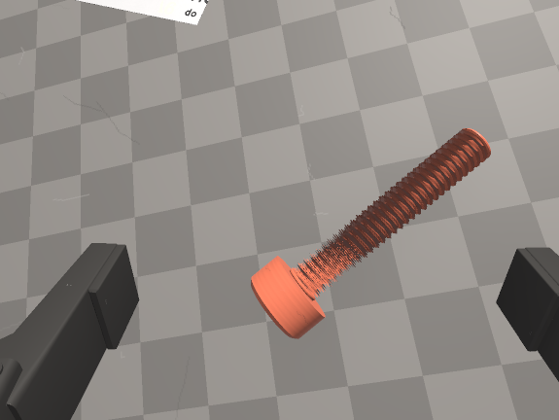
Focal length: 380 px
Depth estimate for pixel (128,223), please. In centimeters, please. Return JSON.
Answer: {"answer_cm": 14.4}
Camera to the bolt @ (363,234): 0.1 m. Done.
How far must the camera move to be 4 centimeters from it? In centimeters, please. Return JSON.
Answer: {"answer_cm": 6}
